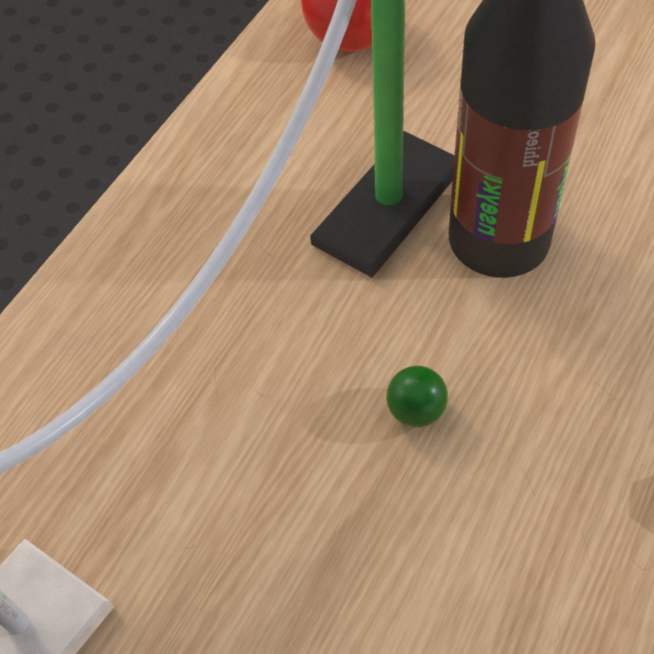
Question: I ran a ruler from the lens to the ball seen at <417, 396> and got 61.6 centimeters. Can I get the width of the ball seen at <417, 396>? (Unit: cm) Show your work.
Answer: Distance from the camera = 61.6 cm (as stated)
Endpoints: (386, 396), (447, 396)
Apparent size = 447 - 386 = 61 px
Focal length: about 980 px
Actual size = distance from the camera * apparent size / focal length = 61.6 * 61 / 980 = 3.8 cm
